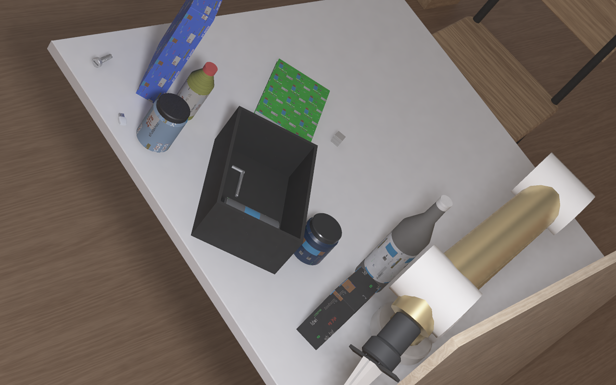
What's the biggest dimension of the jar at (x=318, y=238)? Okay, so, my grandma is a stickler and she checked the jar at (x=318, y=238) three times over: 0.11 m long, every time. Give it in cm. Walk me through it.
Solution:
Physical span = 11.0 cm (your figure)
No estimate is needed, so the answer is 11.0 cm.
